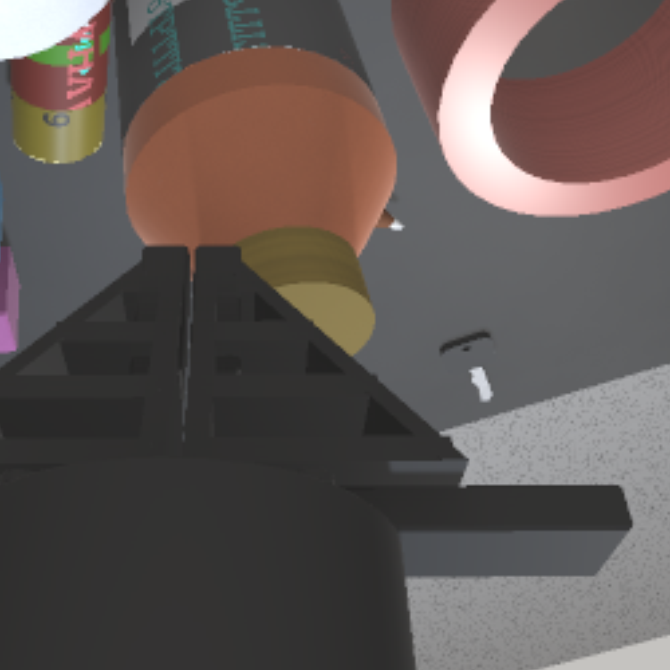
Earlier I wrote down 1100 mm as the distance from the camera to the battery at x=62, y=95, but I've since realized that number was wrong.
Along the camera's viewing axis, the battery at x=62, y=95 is 222 mm out.
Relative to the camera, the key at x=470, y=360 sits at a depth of 419 mm.
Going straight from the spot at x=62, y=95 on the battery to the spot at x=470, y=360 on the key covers 247 mm.
